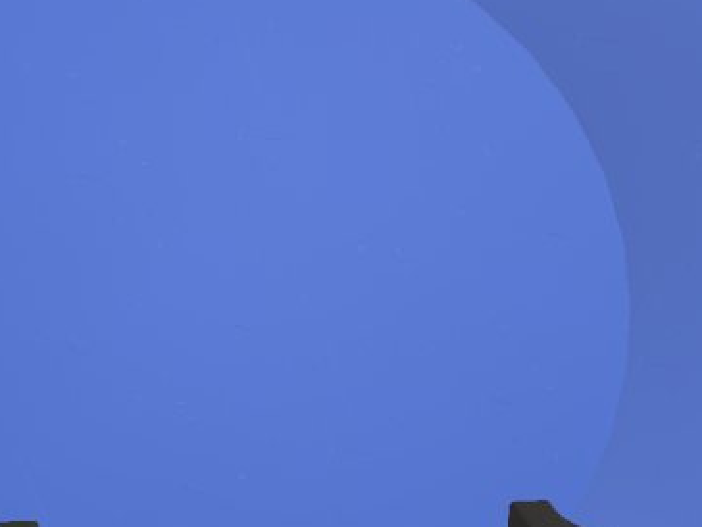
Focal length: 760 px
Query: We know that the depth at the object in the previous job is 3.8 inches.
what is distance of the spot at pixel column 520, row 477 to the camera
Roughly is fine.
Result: 5 inches
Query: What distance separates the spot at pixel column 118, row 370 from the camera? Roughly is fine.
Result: 5 inches
